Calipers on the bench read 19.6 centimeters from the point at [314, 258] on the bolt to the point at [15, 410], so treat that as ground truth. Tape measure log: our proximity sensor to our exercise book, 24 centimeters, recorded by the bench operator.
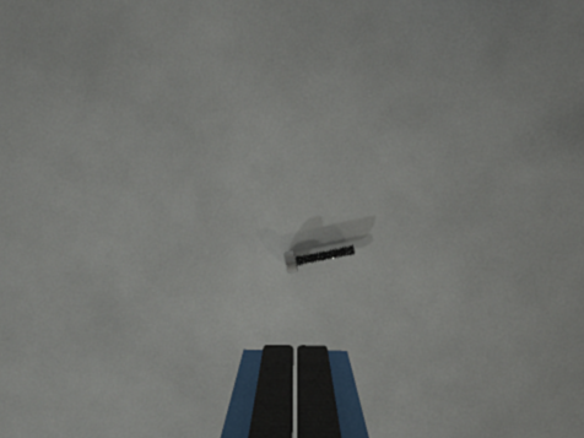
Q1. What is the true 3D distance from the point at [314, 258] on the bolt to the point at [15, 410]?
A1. 19.6 centimeters

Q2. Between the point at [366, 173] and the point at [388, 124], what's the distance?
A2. 2.6 centimeters

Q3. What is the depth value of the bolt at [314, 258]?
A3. 19.8 centimeters

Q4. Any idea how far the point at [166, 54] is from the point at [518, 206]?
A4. 19.3 centimeters

